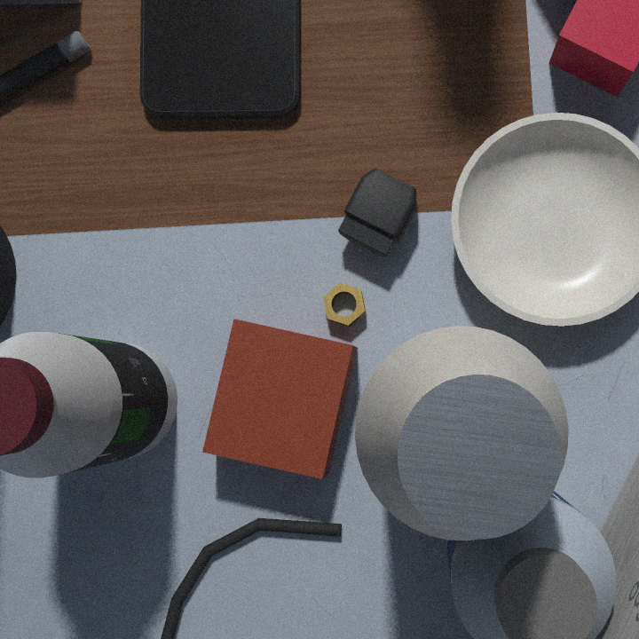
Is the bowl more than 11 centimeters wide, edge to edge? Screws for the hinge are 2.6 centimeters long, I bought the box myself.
no

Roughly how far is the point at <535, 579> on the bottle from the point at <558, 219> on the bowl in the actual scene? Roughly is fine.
approximately 17 centimeters

